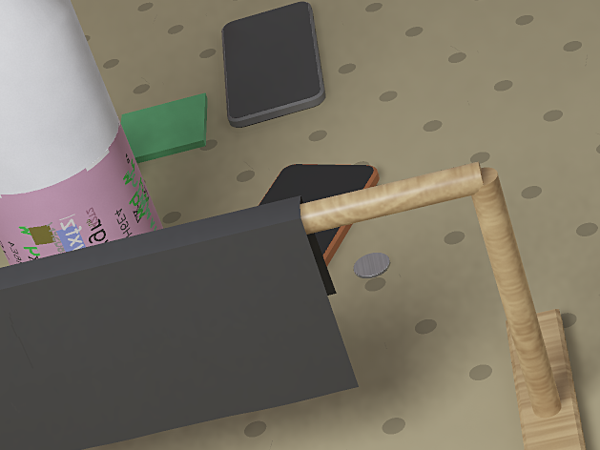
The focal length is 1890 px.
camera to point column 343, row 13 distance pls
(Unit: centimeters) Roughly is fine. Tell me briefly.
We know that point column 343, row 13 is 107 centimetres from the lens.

107 centimetres.

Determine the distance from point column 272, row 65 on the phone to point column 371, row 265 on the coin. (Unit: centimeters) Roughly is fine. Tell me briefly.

It comes to 20 centimetres.

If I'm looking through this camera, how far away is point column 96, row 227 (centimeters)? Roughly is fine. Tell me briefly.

That's 79 centimetres.

